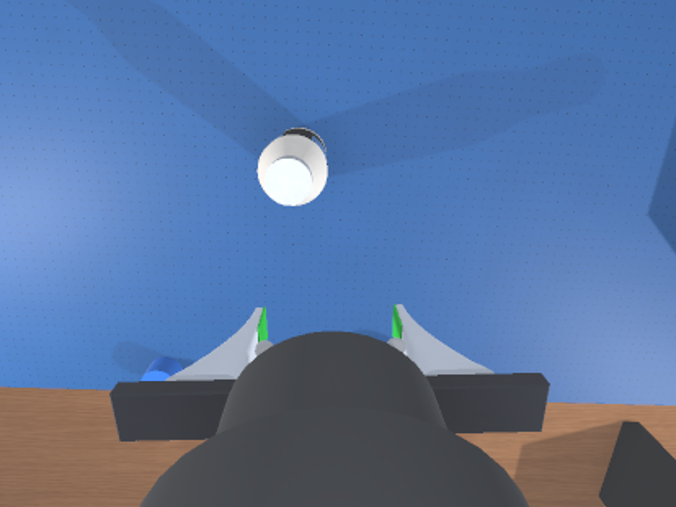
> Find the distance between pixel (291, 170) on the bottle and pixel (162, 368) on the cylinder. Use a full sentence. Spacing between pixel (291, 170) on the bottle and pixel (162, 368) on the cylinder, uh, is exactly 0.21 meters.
The straight-line distance between pixel (291, 170) on the bottle and pixel (162, 368) on the cylinder is 0.21 meters.
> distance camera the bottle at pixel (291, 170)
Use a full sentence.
The distance between the lens and the bottle at pixel (291, 170) is 0.19 meters.
